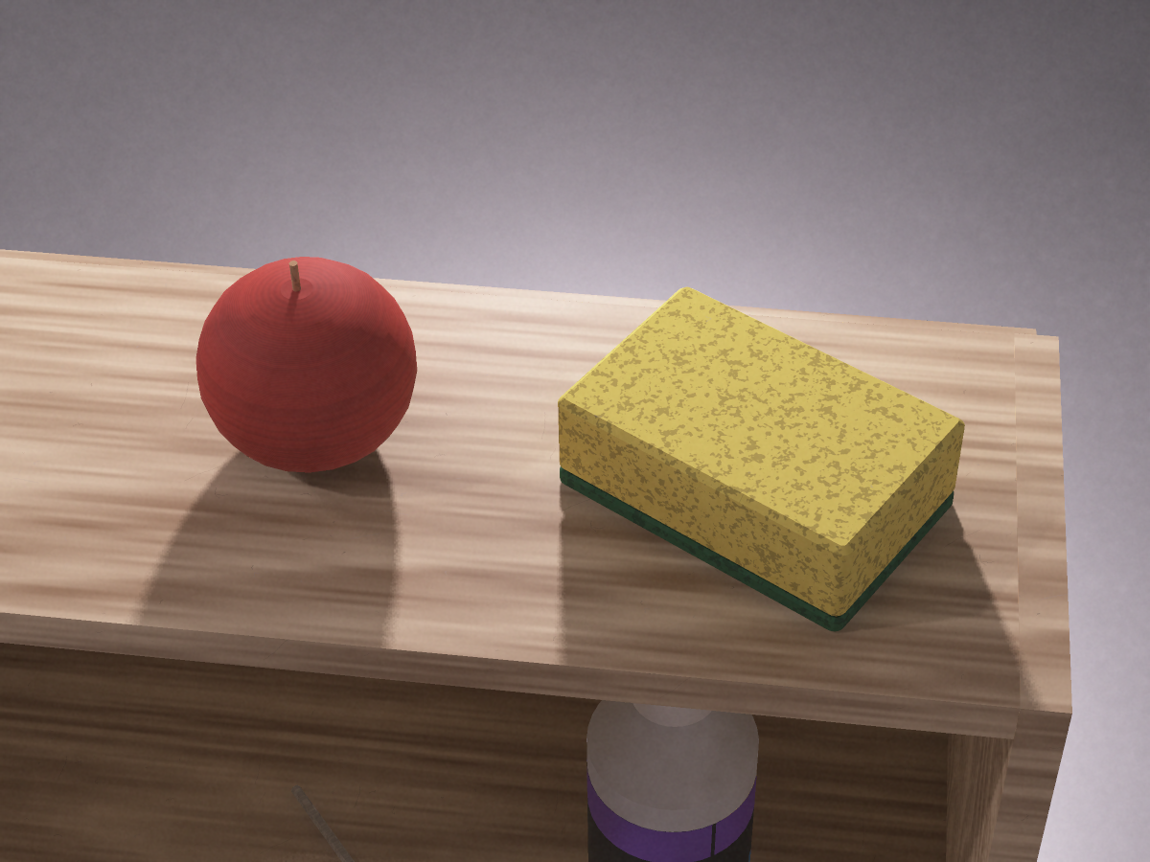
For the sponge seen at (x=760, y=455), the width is 7cm.
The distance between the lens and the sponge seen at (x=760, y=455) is 64cm.
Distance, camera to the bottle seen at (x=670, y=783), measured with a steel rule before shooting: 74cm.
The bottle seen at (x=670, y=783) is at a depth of 74cm.
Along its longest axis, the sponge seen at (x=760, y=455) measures 11cm.
